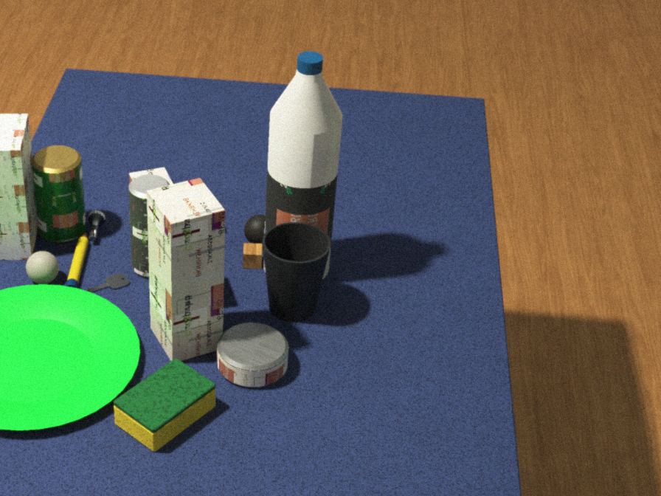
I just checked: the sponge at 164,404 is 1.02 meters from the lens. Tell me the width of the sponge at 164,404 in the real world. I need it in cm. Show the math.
Distance ≈ 102.0 cm (given)
Edges: (146, 378), (184, 429)
Apparent span = √((184 - 146)² + (429 - 378)²) = 64 px
Focal length ≈ 1180 px
Actual span = distance · apparent span / focal length = 102.0 · 64 / 1180 = 5.5 cm
